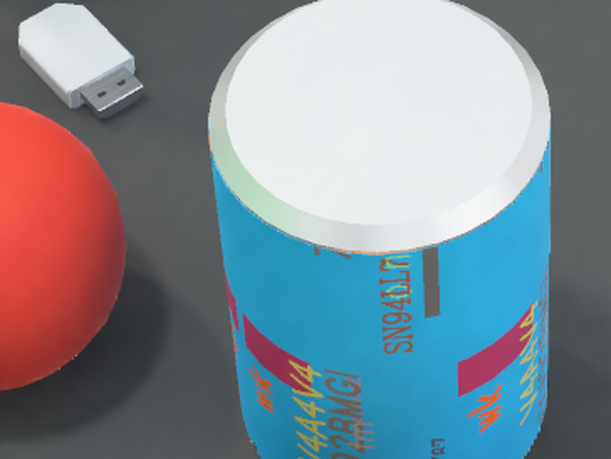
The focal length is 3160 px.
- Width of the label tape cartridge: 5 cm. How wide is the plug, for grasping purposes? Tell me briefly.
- Close to 2.2 cm.
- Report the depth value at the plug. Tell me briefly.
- It's 82.4 cm away.
